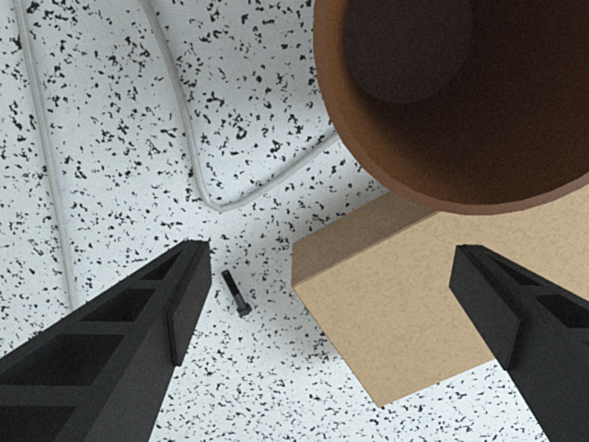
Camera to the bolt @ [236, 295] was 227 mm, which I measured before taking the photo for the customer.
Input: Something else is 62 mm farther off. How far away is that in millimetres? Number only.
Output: 289
